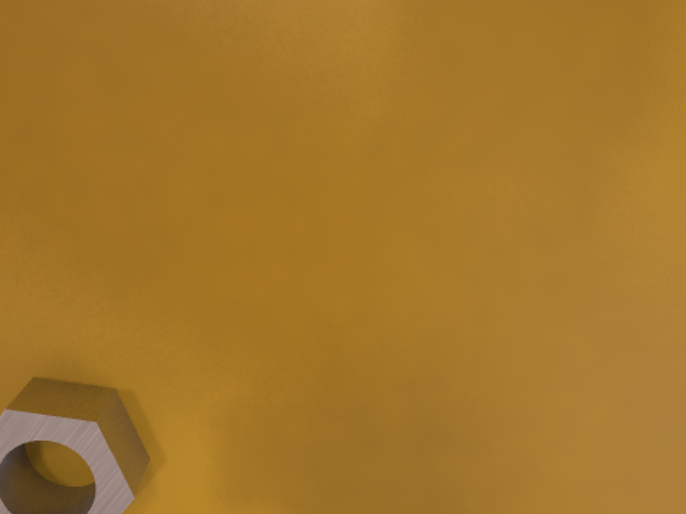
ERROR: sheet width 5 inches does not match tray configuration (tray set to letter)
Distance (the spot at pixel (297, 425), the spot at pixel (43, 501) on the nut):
2 inches
